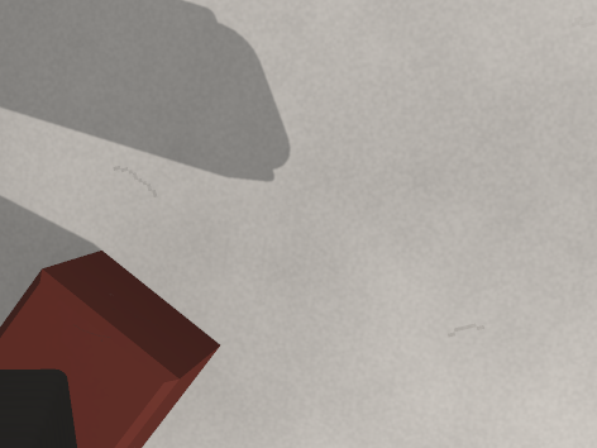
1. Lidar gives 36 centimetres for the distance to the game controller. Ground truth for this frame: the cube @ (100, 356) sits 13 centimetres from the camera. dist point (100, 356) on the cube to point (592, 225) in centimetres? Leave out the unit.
7.1
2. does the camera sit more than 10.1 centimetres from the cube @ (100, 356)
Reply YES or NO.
YES
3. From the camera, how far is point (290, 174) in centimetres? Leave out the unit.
14.7
